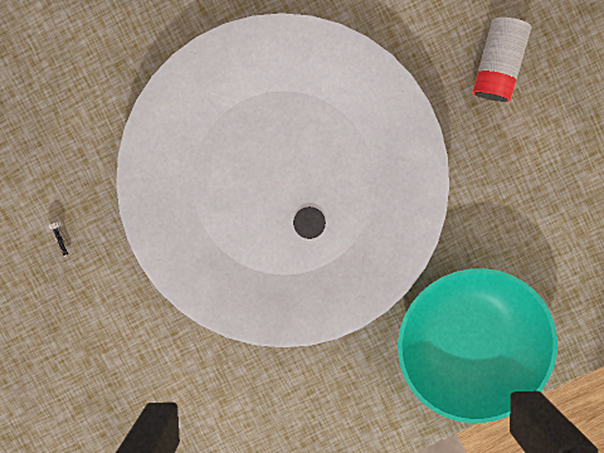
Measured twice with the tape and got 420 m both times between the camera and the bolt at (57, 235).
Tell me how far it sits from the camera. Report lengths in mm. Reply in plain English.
That 420 m doesn't fit this picture. I'd estimate 421mm.
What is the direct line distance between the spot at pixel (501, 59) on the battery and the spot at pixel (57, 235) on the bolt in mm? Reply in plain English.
That's roughly 330mm.
